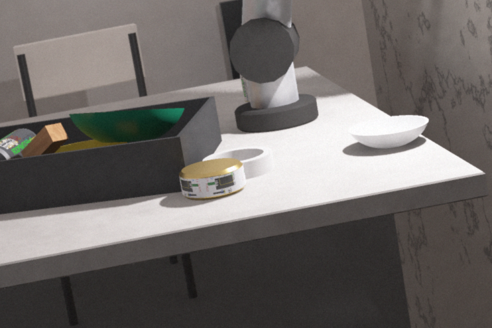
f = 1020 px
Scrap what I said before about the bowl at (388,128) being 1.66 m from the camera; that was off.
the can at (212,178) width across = 0.08 m
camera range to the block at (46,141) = 1.45 m
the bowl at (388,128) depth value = 1.47 m
